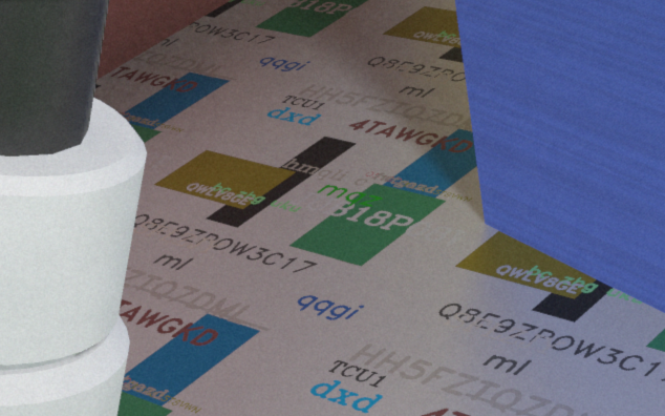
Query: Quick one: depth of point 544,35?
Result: It's roughly 0.716 metres from the lens.
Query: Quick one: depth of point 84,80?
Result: Estimated at 0.387 metres.
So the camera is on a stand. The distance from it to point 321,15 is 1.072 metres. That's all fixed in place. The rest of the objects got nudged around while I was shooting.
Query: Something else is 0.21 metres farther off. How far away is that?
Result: Going by the figure you gave, it's 1.282 metres.
